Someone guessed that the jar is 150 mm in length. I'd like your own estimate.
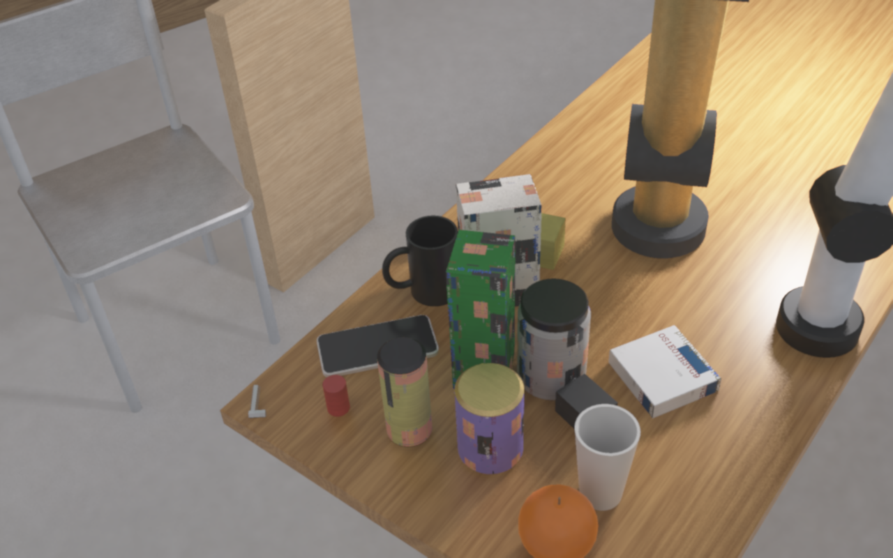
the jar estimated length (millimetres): 145
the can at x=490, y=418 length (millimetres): 125
